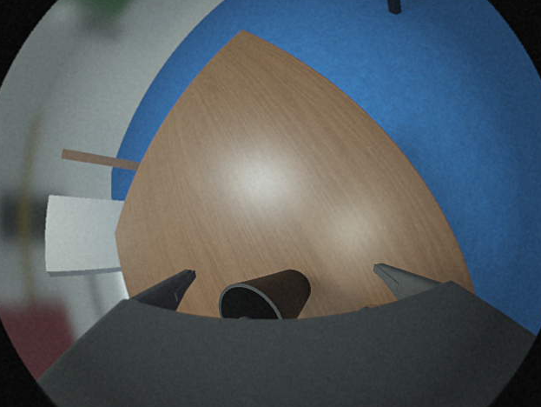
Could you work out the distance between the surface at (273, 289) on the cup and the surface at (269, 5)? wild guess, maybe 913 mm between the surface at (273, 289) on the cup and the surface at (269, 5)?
2708 mm
